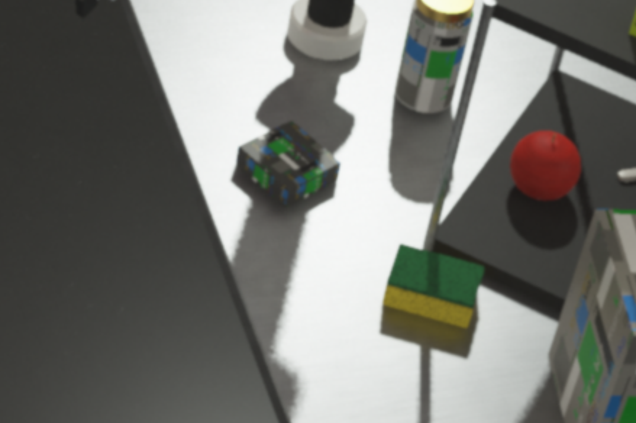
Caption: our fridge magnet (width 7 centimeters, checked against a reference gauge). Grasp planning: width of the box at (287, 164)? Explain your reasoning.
Distance from the camera ≈ 197.1 cm
Edges: (257, 136), (318, 189)
Size in pixels = √((318 − 257)² + (189 − 136)²) = 81 px
Focal length ≈ 1860 px
True size = distance from the camera × size in pixels / focal length = 197.1 × 81 / 1860 = 8.6 cm
